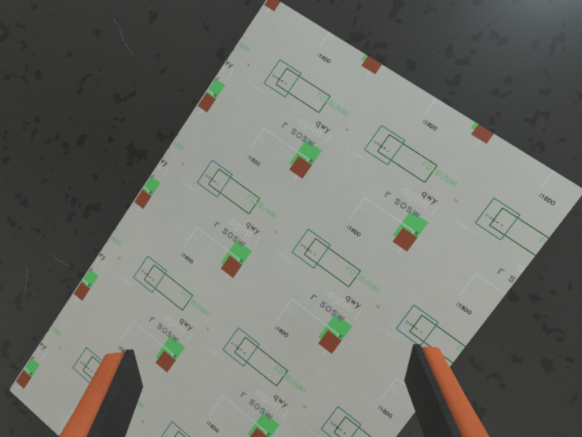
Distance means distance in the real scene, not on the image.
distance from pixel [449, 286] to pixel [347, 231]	45 mm
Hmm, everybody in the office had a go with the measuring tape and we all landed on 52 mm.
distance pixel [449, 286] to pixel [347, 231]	52 mm
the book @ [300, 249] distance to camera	178 mm
